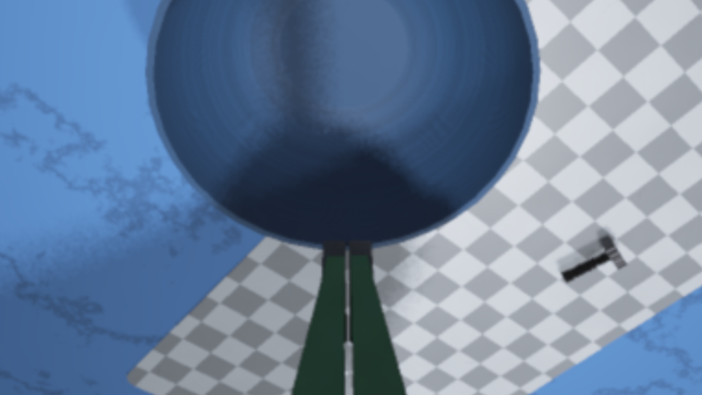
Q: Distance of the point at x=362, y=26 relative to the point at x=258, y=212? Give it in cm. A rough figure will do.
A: 10
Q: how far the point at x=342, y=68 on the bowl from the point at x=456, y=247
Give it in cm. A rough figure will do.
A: 14
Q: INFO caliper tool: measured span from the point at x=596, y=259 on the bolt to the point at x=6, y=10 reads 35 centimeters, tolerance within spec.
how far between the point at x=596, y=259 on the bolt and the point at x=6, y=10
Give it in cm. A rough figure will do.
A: 35
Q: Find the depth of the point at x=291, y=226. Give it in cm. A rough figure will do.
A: 27
